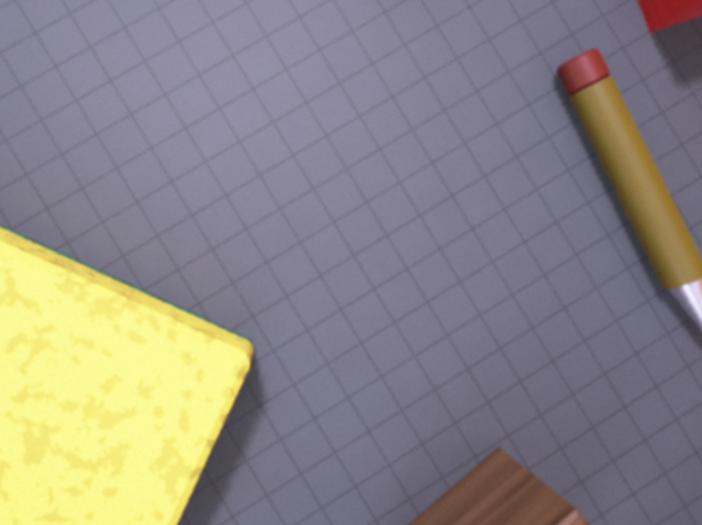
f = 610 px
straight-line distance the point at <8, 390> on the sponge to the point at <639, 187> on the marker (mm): 181
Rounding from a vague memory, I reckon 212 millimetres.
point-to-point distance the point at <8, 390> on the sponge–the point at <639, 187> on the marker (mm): 181
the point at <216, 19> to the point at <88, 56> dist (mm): 41
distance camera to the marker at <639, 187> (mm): 185
